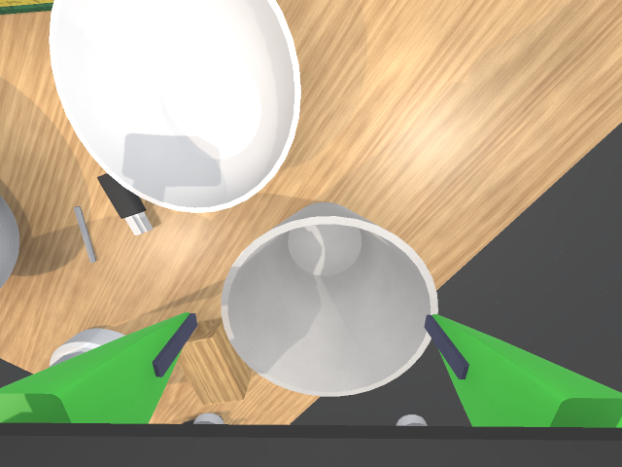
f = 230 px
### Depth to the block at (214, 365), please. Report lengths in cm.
Around 20 cm.

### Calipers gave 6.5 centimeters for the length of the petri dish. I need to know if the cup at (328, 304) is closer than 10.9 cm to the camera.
No.

